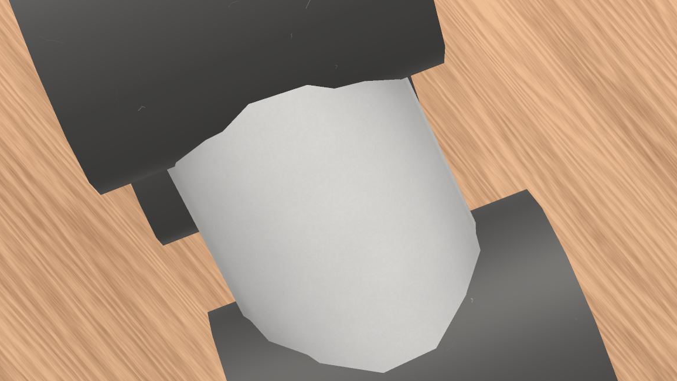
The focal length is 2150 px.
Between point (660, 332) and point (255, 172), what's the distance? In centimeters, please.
39.7
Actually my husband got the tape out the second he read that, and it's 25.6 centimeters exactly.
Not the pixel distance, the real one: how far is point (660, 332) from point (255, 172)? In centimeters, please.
25.6
